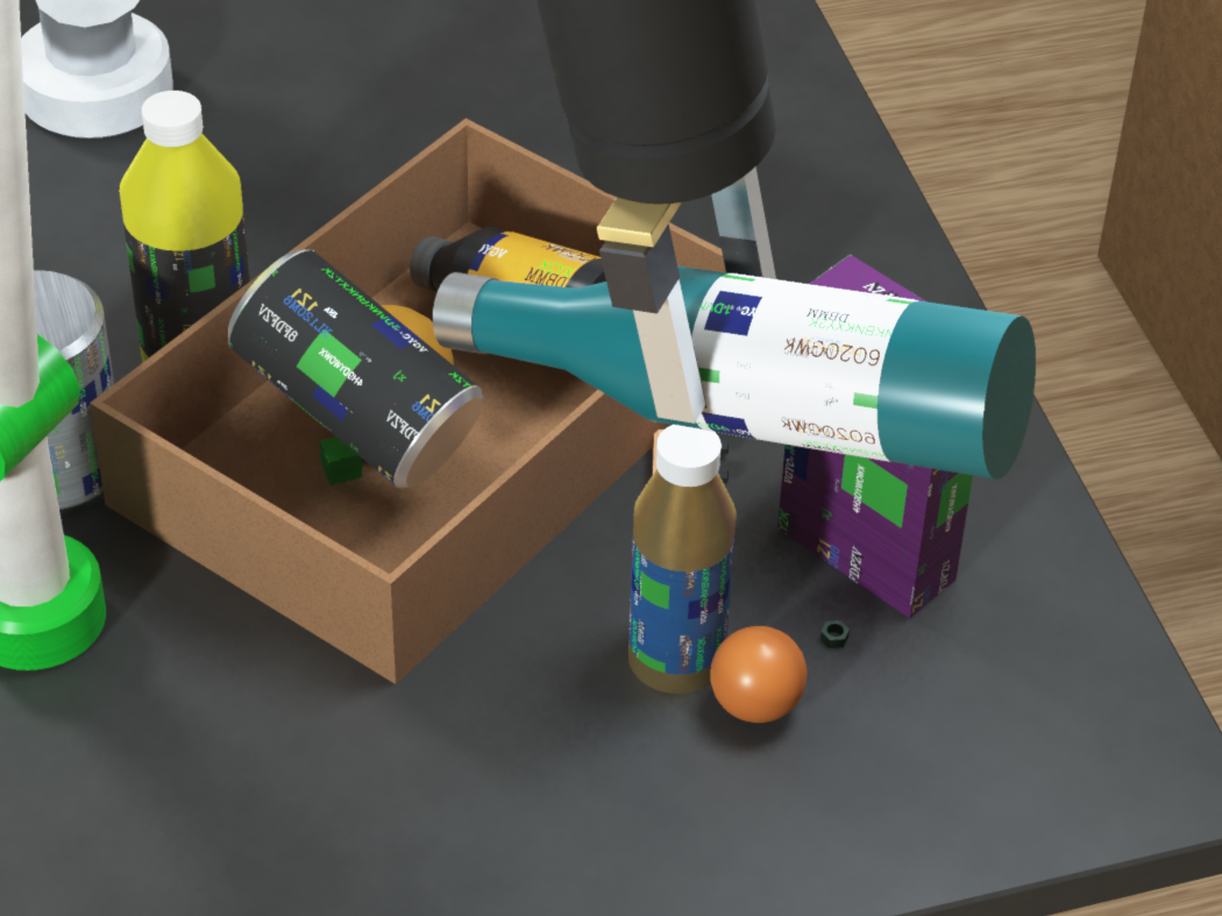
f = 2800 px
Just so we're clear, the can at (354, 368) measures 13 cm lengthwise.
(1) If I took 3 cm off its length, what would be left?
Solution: 10 cm
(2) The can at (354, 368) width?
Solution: around 6 cm
